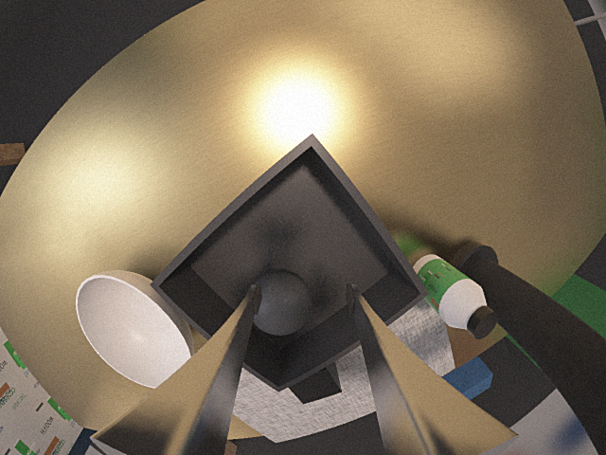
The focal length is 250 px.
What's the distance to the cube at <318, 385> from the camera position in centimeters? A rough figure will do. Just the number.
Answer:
26
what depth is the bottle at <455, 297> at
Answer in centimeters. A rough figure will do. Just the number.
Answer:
20
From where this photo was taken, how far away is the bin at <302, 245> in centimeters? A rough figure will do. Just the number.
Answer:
26
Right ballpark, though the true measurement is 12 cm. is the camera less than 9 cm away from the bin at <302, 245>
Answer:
Nope.
